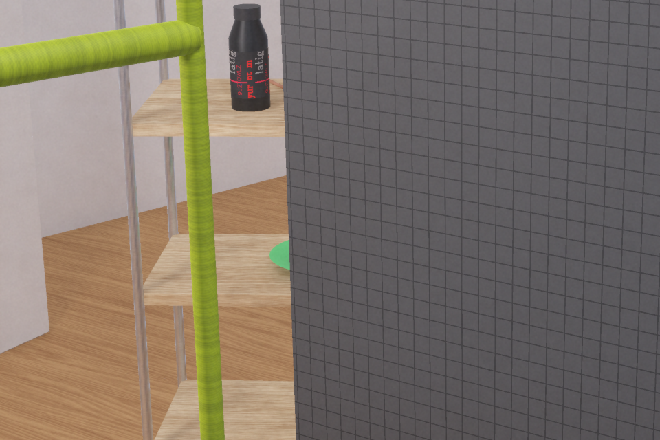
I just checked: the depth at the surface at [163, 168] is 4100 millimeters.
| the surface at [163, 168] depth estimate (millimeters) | 4100 |
